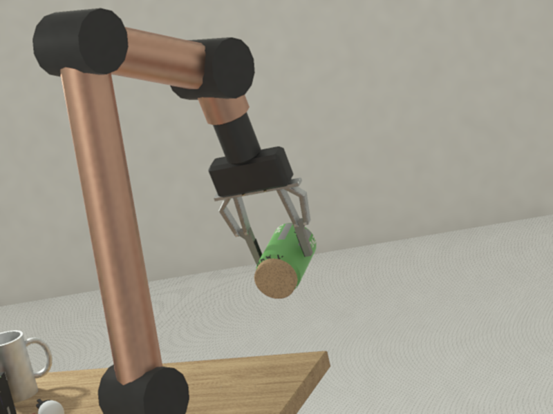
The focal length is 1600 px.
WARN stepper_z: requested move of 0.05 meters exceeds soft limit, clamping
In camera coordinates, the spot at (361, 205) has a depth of 5.92 meters.
